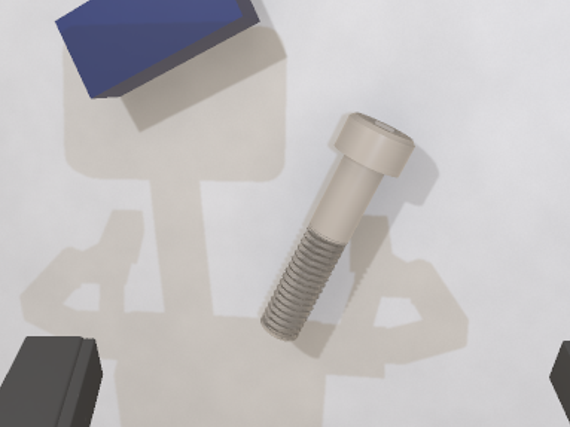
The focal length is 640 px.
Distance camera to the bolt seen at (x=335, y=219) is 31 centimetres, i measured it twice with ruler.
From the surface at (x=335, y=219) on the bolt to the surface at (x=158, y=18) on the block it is 13 centimetres.
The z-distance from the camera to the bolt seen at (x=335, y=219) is 31 centimetres.
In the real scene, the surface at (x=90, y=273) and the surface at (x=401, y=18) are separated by 23 centimetres, point to point.
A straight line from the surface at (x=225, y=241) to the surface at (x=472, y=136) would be 14 centimetres long.
